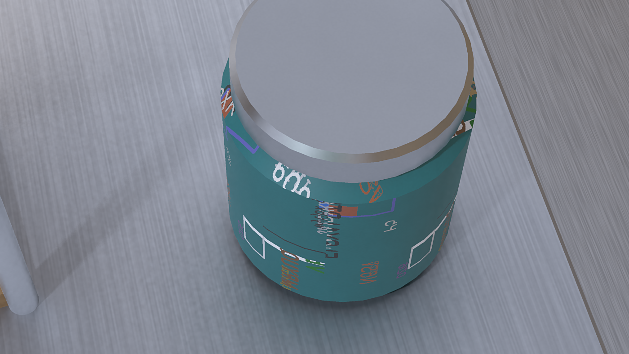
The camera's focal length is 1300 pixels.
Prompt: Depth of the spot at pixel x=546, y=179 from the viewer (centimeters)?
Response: Its depth is about 151.4 cm.

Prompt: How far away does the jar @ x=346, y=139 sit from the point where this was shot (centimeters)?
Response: That's 37.1 cm.

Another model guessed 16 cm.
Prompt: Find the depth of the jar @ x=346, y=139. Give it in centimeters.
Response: I'd say 37.1 cm.

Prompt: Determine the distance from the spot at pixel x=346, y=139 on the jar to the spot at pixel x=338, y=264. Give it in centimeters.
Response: Somewhere around 6.1 cm.

